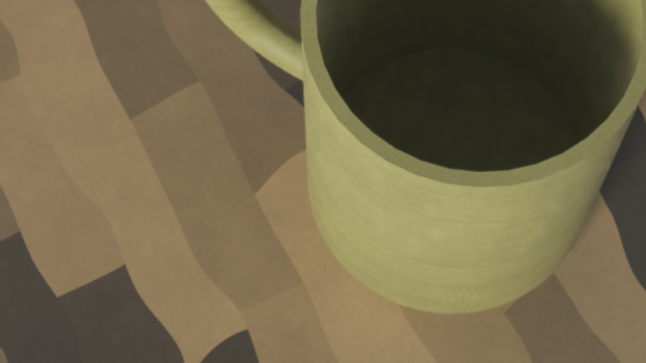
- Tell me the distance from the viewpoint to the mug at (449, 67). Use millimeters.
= 453
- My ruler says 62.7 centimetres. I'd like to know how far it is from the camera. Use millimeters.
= 627
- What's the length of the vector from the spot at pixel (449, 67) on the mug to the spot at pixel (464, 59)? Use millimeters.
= 6
